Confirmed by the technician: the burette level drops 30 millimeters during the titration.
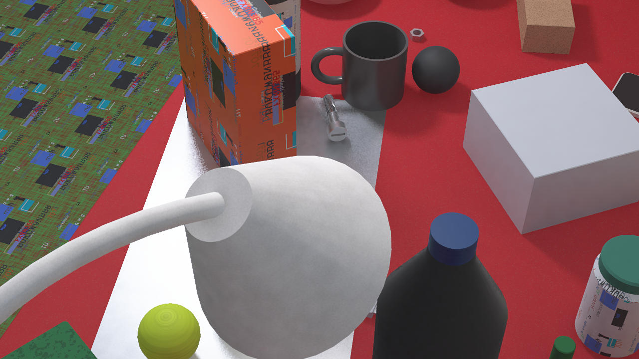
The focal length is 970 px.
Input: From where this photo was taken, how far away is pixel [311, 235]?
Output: Roughly 506 millimeters.
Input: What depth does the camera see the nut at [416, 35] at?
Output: Roughly 1228 millimeters.
